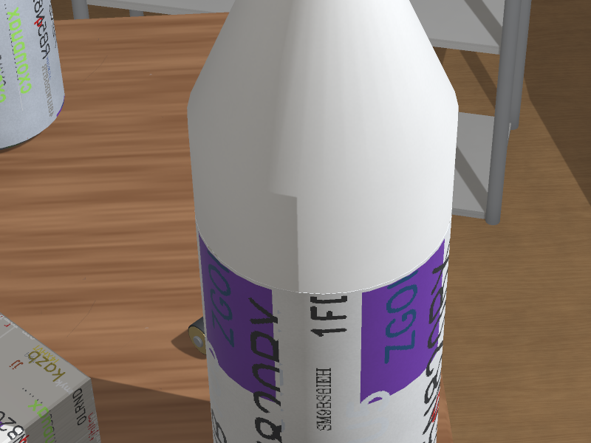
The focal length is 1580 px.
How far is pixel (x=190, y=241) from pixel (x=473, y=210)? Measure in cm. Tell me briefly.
About 135.6 centimetres.
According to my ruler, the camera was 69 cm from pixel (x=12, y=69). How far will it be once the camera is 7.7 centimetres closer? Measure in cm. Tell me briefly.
That comes to 61.3 centimetres.
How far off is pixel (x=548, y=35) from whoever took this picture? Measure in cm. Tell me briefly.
That's 229.8 centimetres.
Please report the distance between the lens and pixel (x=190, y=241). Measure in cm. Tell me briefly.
67.7 centimetres.
